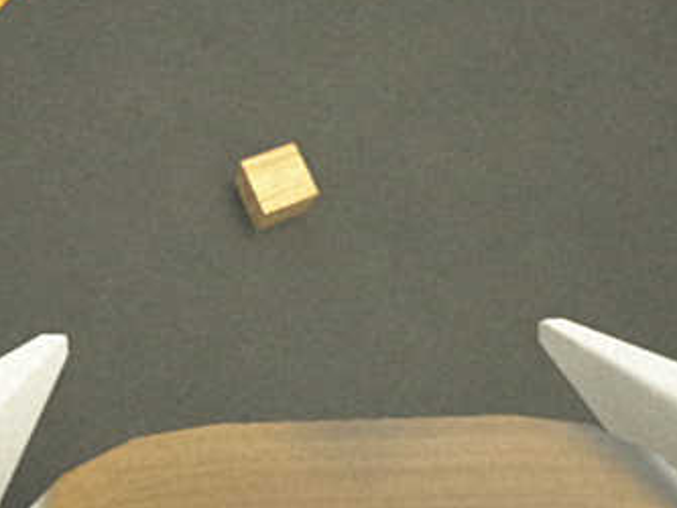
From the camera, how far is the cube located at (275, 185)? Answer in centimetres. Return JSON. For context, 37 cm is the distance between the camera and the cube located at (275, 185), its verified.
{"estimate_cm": 37}
